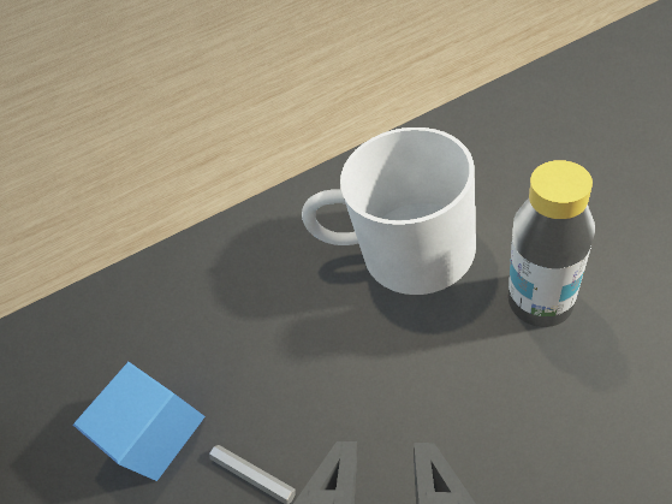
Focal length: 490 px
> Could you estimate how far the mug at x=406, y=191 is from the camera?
39.9 cm
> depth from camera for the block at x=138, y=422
30.7 cm
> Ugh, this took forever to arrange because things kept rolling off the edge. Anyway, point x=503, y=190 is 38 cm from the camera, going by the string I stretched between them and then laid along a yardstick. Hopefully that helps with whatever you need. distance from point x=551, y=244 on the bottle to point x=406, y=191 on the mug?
15 cm
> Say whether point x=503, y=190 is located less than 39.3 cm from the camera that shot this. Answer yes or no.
Yes
